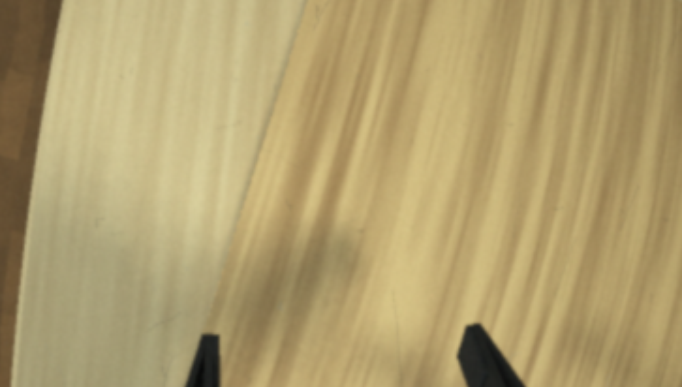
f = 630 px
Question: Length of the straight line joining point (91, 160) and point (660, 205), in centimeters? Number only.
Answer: 20.1

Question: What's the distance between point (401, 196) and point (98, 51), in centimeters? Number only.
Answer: 10.3

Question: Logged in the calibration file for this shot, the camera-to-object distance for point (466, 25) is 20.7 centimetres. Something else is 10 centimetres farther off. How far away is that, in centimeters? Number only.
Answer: 30.7

